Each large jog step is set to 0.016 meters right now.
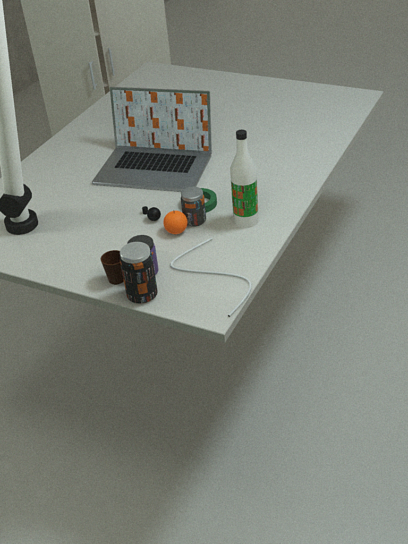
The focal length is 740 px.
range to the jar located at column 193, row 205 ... 2.18 meters
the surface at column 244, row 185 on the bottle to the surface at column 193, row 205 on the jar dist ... 0.17 meters
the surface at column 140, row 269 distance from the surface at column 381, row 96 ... 1.42 meters
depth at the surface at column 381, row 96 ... 2.83 meters
